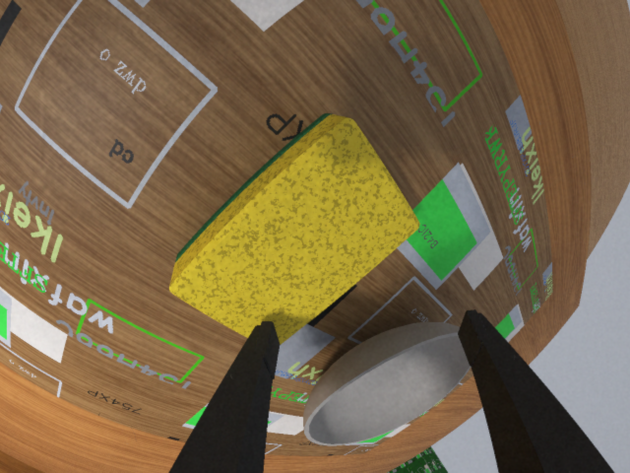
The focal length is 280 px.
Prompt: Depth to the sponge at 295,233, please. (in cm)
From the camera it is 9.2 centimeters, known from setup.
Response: 9.2 centimeters

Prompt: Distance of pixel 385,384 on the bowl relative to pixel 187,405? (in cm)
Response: 16 centimeters

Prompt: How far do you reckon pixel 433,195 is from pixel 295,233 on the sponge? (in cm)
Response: 8.1 centimeters

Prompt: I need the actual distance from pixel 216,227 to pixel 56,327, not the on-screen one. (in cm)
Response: 12.5 centimeters

